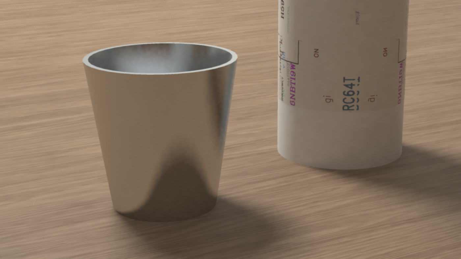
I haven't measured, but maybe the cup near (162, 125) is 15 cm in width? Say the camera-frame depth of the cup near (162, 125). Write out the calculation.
Actual span ≈ 7.4 cm
Edges: (97, 132), (226, 132)
Span in the image = 226 - 97 = 129 px
Focal length ≈ 920 px
Depth = focal length · actual span / span in the image = 920 · 7.4 / 129 = 52.8 cm
